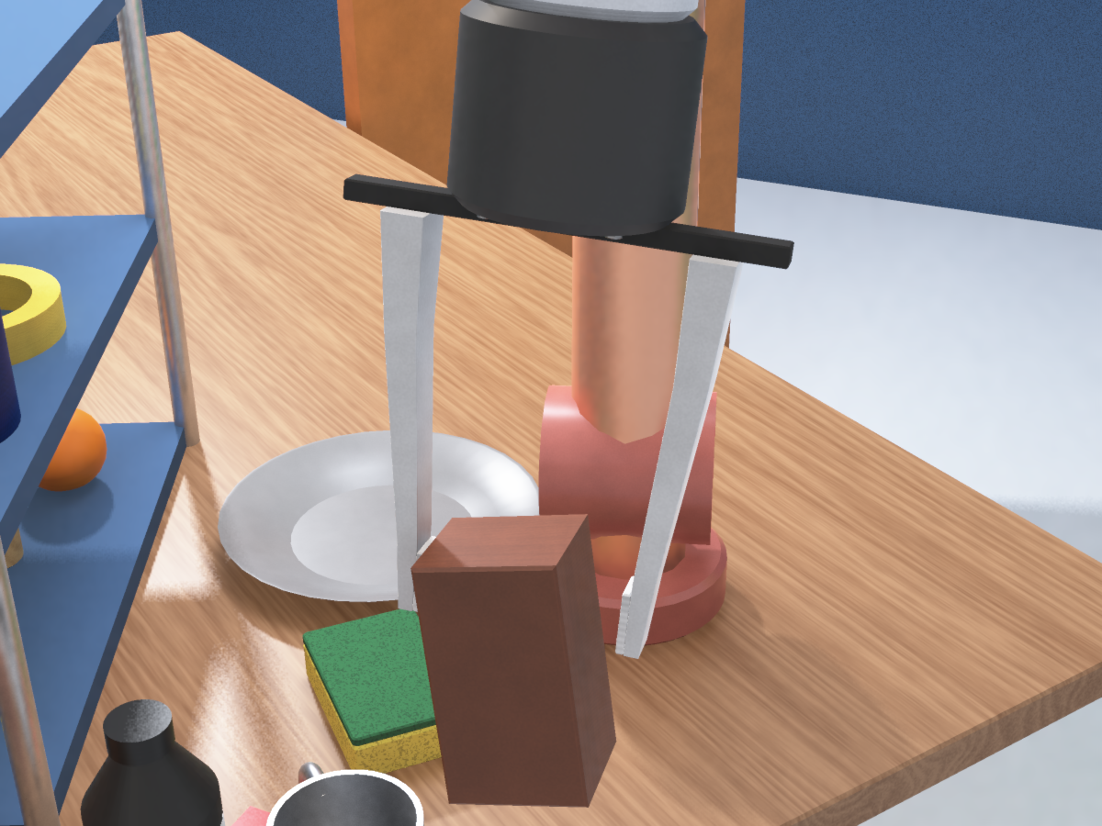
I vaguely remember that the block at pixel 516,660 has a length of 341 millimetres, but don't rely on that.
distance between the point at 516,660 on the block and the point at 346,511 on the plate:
700 millimetres
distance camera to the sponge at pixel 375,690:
916 millimetres
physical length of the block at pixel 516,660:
85 millimetres
